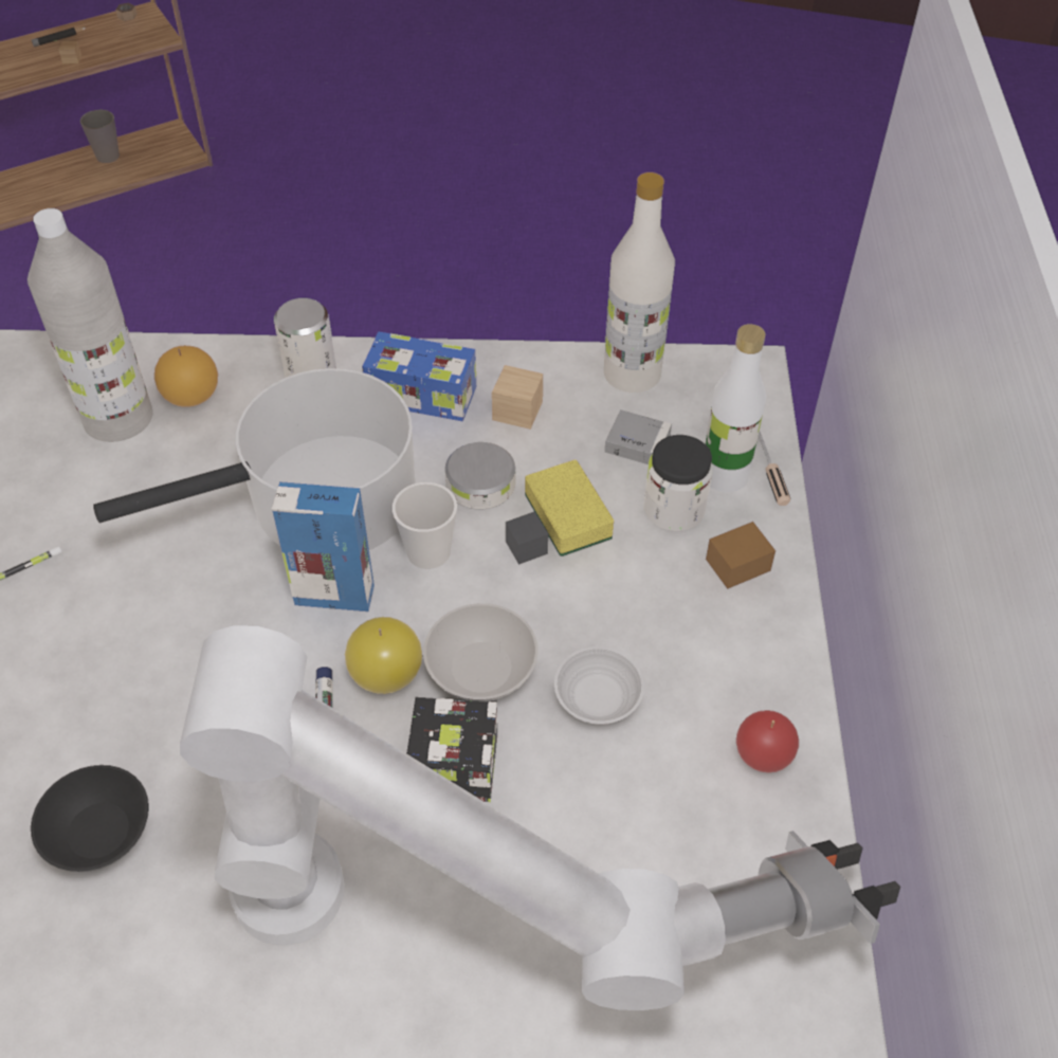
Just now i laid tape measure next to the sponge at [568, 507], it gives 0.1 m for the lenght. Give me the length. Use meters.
The longest visible dimension of the sponge at [568, 507] is 0.1 m.
